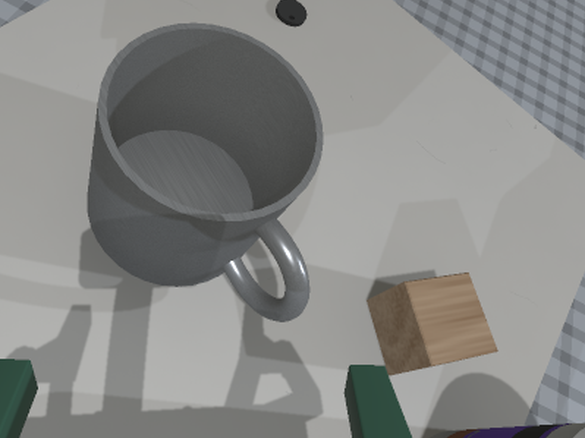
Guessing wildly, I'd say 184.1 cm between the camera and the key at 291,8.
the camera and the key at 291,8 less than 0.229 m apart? No
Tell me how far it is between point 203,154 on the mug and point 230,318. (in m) 0.09 m
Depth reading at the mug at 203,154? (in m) 0.295 m
